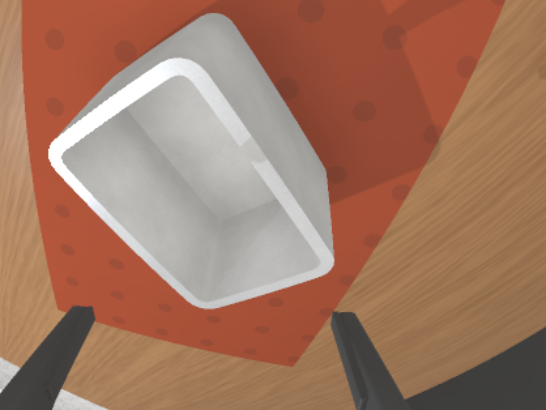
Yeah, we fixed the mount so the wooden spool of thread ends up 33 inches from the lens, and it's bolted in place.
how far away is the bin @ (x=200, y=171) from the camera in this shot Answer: Around 10.1 inches.
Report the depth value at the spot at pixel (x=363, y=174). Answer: Around 10 inches.
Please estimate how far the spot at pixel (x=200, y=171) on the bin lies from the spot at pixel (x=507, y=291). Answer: Around 11.7 inches.
